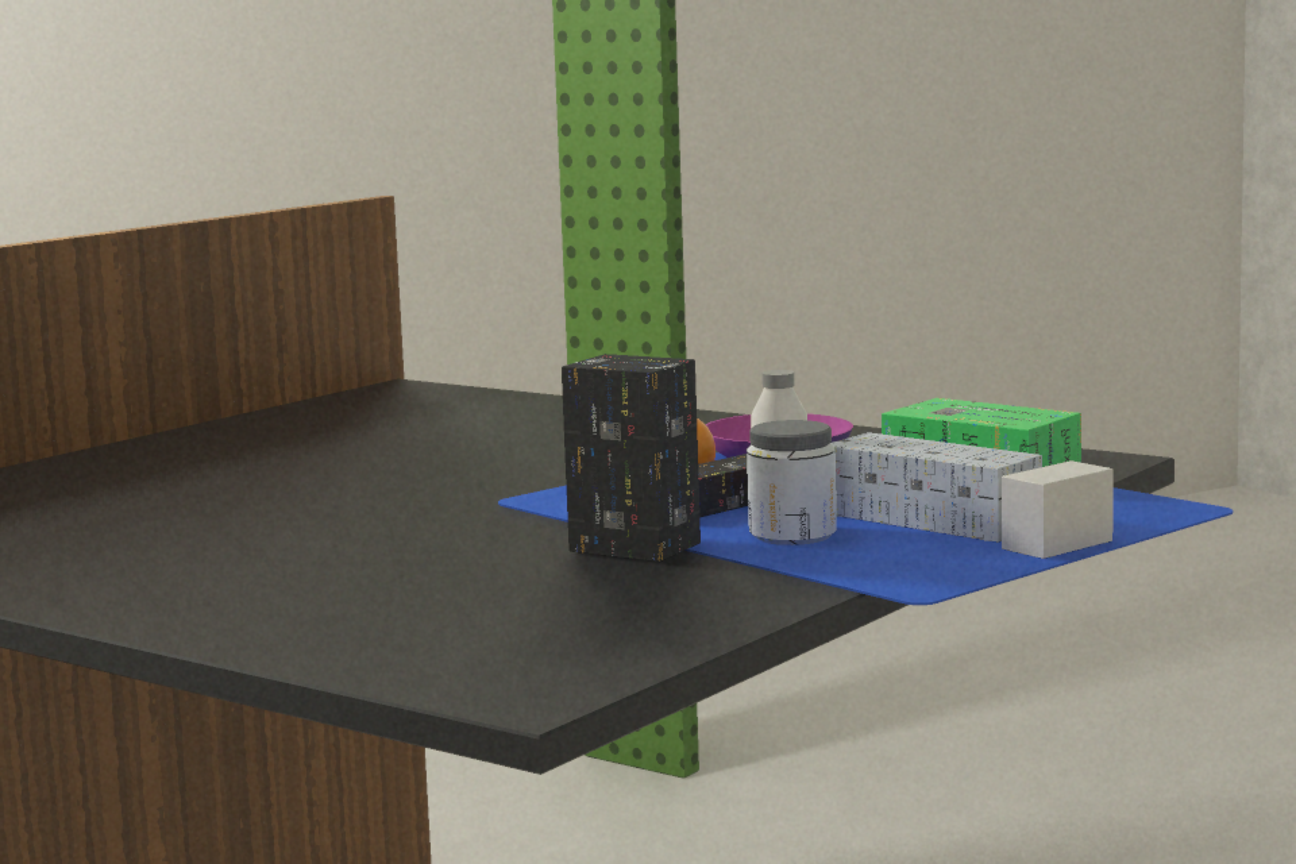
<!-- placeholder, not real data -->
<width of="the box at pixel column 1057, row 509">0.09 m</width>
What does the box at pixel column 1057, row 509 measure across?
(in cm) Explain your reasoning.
Distance ≈ 190.9 cm
Edges: (1002, 509), (1111, 509)
Size in pixels = 1111 - 1002 = 109 px
Focal length ≈ 2210 px
Real size = distance * size in pixels / focal length = 190.9 * 109 / 2210 = 9.4 cm
